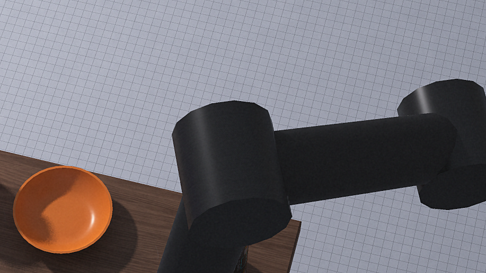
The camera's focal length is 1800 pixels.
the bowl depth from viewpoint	2.28 meters
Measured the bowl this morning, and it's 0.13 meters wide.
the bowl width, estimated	0.13 meters
